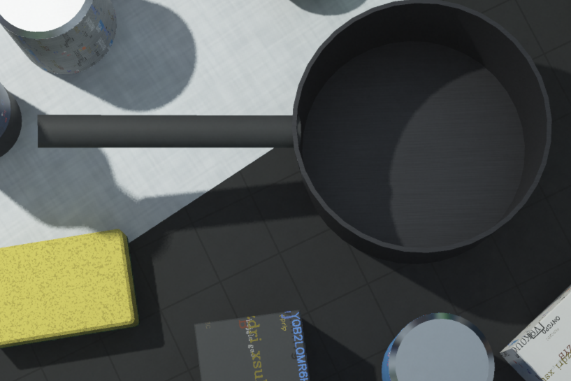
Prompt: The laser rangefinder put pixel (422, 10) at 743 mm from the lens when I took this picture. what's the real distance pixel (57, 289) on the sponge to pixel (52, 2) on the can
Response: 146 mm

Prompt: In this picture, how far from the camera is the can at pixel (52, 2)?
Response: 726 mm

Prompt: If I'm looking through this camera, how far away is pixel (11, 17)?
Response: 725 mm

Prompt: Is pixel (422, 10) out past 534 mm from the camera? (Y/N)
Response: Y

